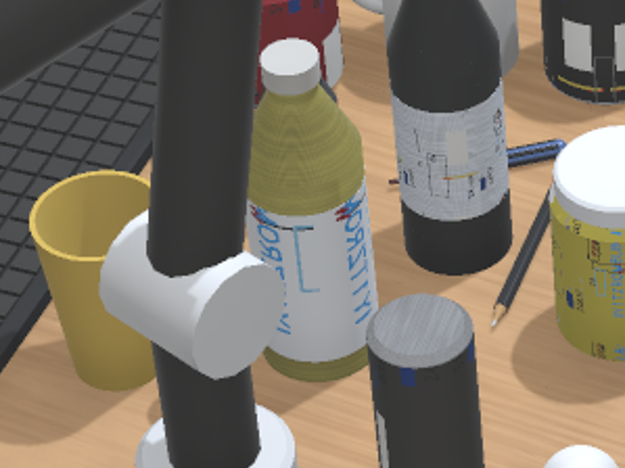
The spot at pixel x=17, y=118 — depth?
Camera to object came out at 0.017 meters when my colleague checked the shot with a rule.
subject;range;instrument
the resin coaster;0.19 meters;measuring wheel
Roughly 2.33 meters. The 0.017 meters figure must have the wrong number or unit.

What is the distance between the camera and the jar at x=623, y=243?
It's about 2.1 meters away.

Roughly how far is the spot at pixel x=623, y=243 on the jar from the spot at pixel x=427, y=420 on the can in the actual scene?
I get 0.17 meters.

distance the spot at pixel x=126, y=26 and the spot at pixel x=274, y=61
That's roughly 0.34 meters.

